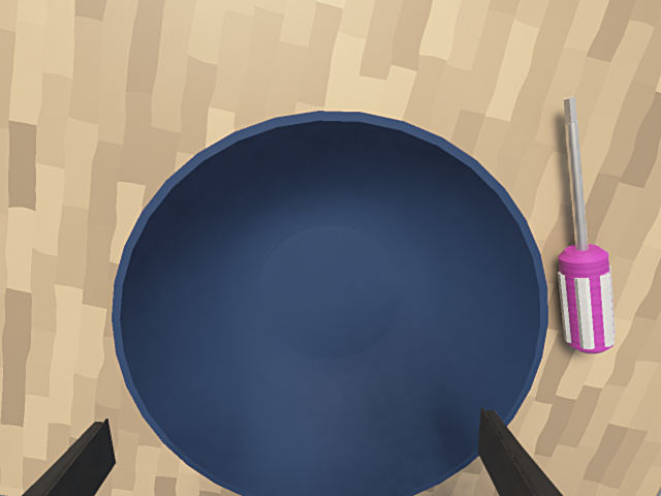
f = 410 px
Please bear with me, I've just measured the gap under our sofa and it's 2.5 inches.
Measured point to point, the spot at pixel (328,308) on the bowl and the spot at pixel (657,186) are 6.3 inches apart.
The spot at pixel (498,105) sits 6.9 inches from the camera.
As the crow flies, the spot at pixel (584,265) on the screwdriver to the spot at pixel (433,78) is 4 inches.
